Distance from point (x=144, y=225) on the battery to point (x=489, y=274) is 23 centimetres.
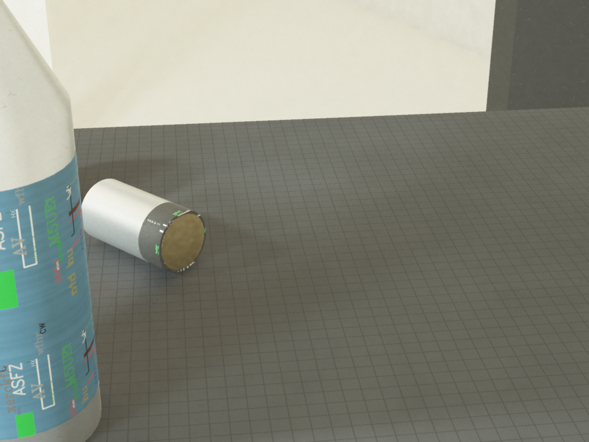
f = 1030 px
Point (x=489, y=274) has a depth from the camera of 69 centimetres.
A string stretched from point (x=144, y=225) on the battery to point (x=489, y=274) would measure 23 centimetres.
